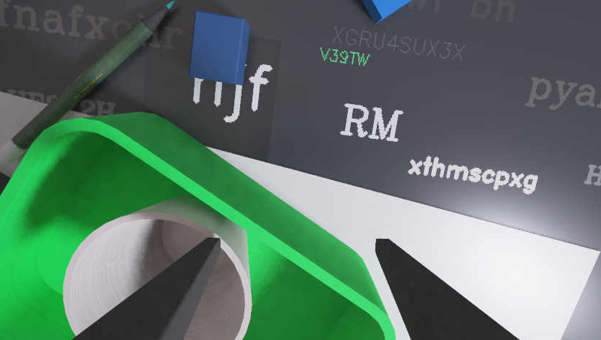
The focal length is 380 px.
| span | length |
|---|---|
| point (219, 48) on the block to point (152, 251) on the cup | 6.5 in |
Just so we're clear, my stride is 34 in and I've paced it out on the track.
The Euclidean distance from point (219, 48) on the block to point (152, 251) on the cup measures 6.5 in.
